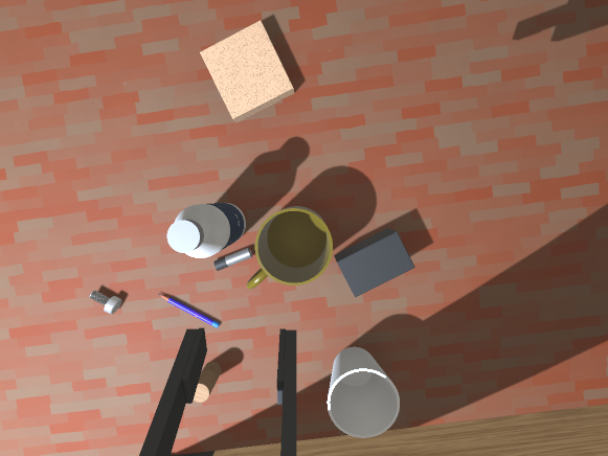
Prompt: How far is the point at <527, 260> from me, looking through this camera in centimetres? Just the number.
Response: 49.1

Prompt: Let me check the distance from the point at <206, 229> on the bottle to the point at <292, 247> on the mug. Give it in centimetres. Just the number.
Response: 16

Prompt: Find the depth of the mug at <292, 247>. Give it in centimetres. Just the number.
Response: 49

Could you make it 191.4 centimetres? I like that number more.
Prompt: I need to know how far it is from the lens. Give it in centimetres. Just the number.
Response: 49

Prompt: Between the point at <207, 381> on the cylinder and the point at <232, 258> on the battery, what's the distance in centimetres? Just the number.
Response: 15.6

